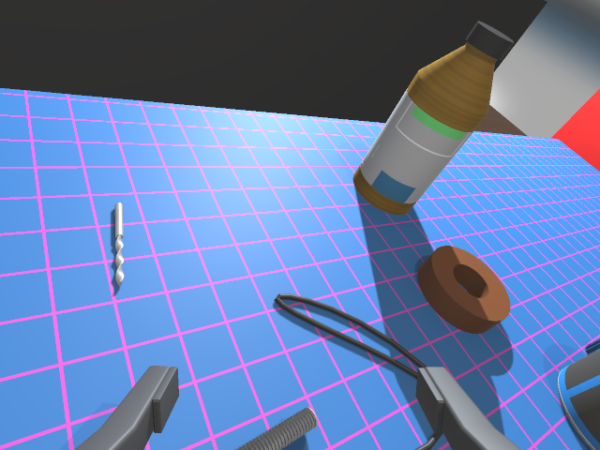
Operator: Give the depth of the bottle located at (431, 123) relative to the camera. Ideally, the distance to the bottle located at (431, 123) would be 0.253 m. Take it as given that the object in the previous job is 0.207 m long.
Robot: 0.291 m.
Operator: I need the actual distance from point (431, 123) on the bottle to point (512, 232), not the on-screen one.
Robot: 0.206 m.
